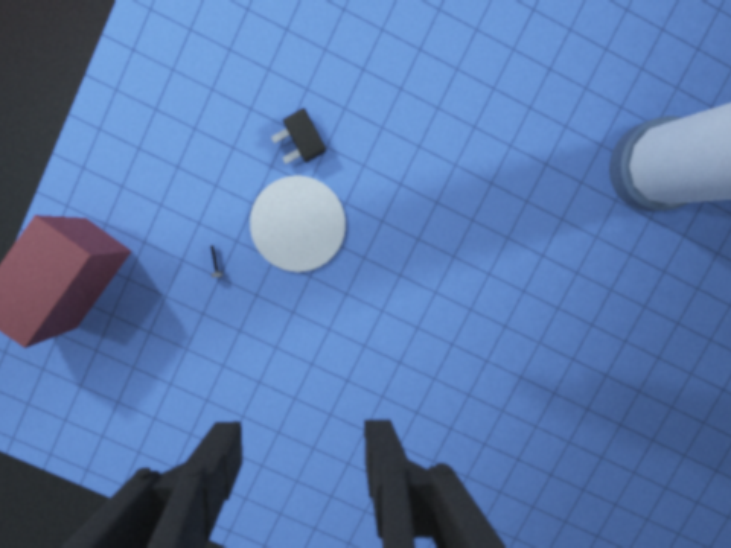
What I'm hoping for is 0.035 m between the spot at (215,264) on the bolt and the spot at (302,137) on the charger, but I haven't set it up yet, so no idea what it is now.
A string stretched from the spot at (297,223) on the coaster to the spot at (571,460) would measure 0.388 m.
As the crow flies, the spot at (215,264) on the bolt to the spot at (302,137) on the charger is 0.148 m.
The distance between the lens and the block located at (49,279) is 0.327 m.
